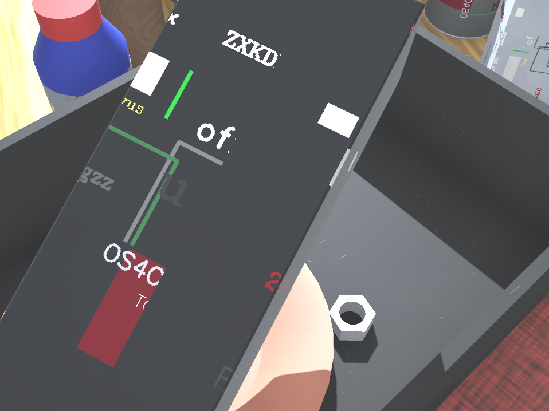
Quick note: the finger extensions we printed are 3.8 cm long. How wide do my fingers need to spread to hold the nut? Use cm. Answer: 2.1 cm
